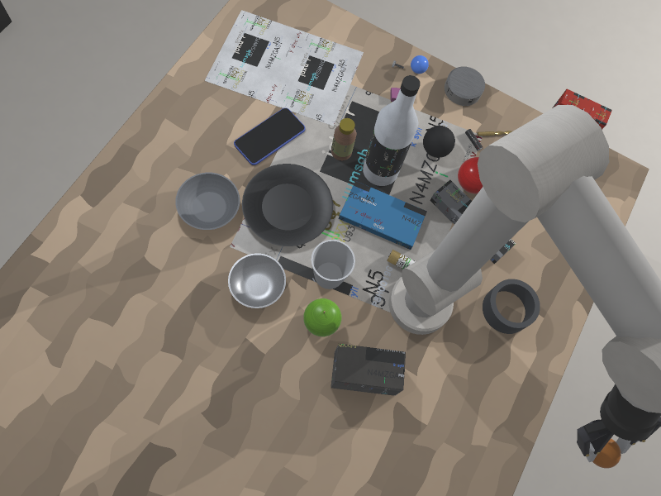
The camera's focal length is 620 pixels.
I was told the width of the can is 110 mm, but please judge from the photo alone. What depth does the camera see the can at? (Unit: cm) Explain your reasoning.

True size ~ 8.1 cm
Opposite edges: (448, 77), (481, 94)
Size in pixels = sqrt((481 - 448)**2 + (94 - 77)**2) = 37 px
Distance = focal length * true size / size in pixels = 620 * 8.1 / 37 = 135.7 cm
